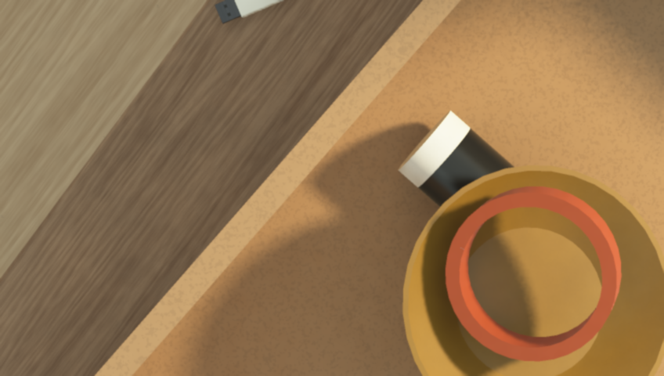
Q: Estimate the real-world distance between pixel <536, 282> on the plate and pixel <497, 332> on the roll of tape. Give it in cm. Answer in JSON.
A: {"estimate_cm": 4.4}
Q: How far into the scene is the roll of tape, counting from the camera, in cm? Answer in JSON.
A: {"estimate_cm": 82.2}
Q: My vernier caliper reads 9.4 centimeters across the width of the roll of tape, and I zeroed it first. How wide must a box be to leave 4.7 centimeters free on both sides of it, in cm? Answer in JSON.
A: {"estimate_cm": 18.8}
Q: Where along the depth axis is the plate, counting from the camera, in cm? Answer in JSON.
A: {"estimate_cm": 85}
